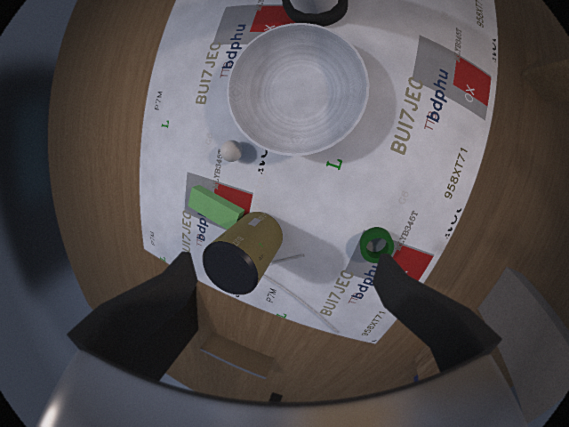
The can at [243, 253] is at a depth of 21.2 cm.
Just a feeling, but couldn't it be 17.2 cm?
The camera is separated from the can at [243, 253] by 21.2 cm.
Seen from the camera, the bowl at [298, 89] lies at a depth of 23.6 cm.
